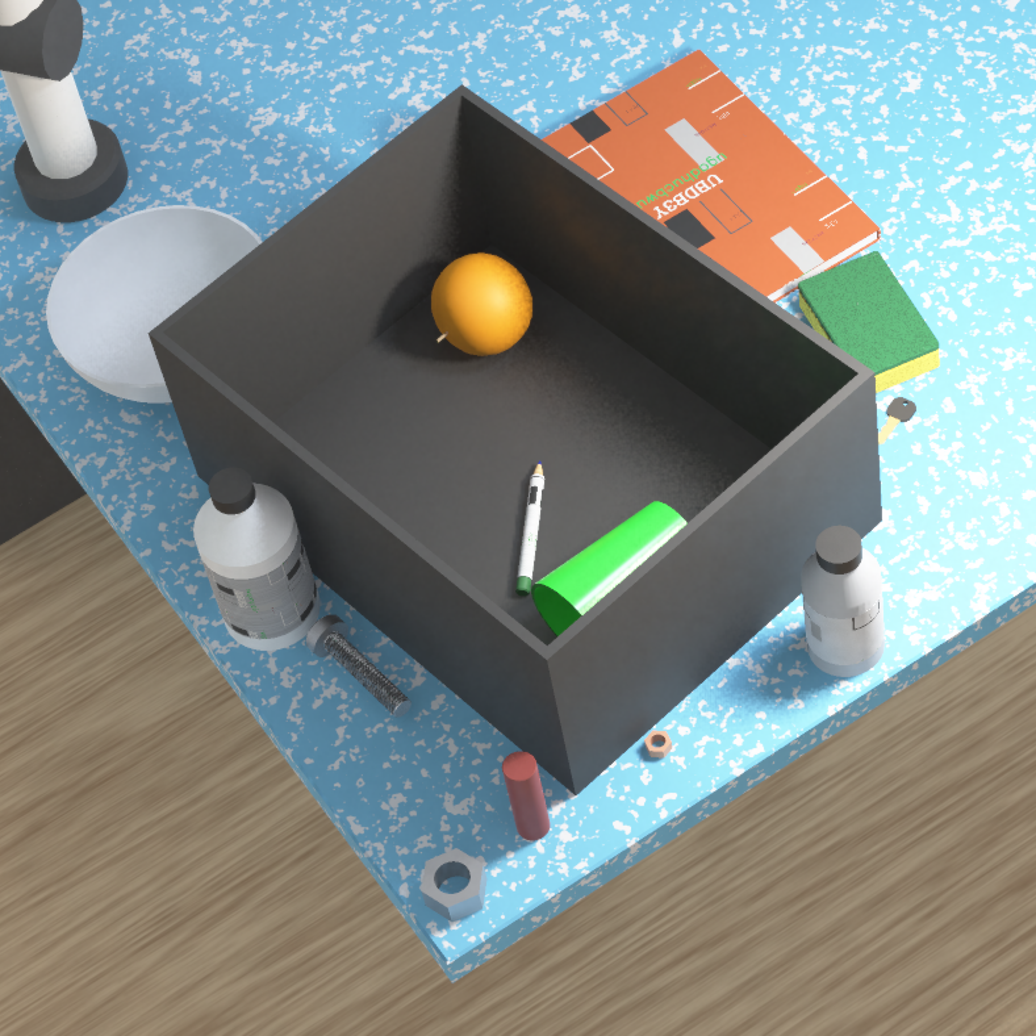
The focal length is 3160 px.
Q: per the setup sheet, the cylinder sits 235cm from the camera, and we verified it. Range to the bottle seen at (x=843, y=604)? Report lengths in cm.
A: It's 237cm away.
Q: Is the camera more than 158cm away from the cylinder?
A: yes
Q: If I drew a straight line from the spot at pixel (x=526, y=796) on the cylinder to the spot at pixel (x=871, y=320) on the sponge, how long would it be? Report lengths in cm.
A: I get 54cm.
